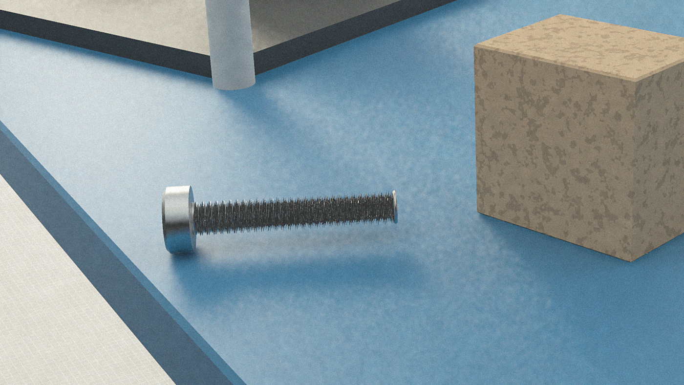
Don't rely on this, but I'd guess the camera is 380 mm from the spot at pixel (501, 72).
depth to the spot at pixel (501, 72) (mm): 474
